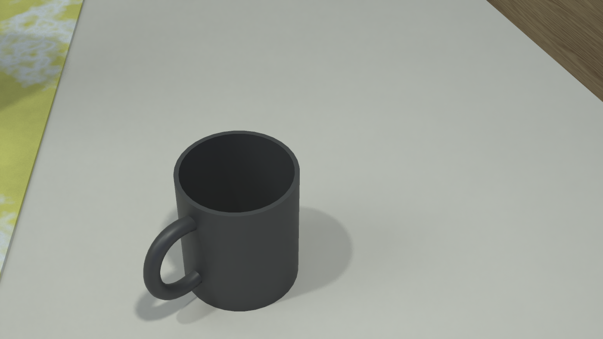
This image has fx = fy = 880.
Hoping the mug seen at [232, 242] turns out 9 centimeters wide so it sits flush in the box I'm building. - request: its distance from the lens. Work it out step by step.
Real size ≈ 7.5 cm
Opposite edges: (177, 210), (298, 230)
Size in the image = √((298 − 177)² + (230 − 210)²) = 123 px
Distance = focal length × real size / size in the image = 880 × 7.5 / 123 = 53.7 cm
